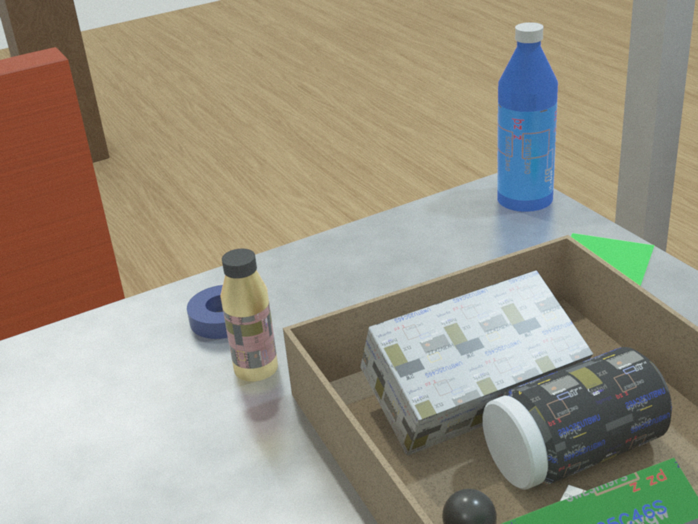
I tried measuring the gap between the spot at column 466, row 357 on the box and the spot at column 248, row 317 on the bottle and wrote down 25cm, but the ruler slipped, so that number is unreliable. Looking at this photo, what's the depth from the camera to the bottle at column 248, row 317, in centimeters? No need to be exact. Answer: Roughly 85cm.
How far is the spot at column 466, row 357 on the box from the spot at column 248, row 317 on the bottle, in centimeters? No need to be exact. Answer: Roughly 20cm.
